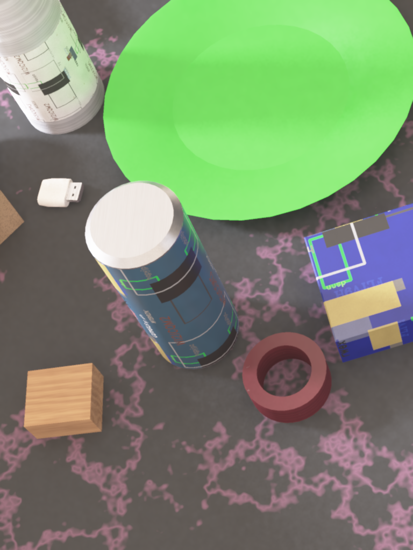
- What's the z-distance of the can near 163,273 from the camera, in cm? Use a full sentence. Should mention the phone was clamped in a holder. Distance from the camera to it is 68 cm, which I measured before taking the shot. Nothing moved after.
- The depth of the can near 163,273 is 68 cm.
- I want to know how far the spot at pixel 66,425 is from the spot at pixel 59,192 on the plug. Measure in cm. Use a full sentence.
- Between the spot at pixel 59,192 on the plug and the spot at pixel 66,425, the distance is 21 cm.
